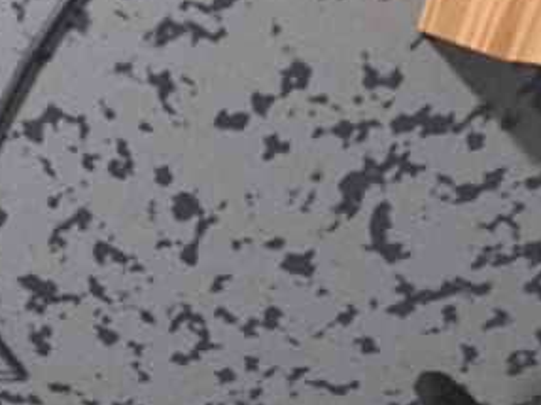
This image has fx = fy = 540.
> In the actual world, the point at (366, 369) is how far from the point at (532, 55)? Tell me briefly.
It comes to 13.9 cm.
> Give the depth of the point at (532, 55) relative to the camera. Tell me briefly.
13.1 cm.
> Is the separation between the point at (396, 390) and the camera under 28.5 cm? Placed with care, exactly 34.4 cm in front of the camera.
no
